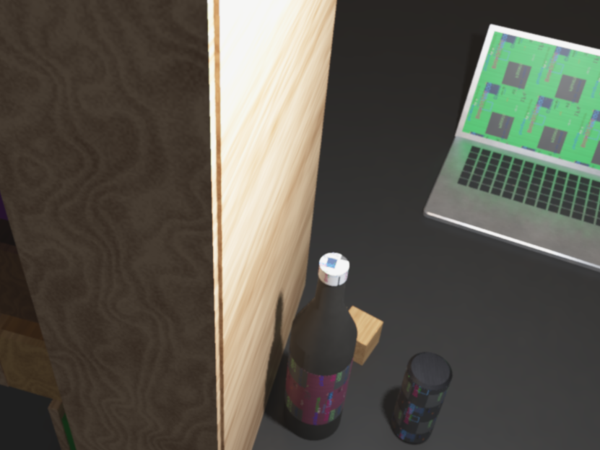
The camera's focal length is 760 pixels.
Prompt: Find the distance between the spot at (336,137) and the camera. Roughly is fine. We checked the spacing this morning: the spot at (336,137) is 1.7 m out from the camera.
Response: 1.7 m

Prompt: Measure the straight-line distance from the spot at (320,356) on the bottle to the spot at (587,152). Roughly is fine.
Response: Roughly 0.9 m

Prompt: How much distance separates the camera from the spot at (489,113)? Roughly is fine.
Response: Roughly 1.68 m

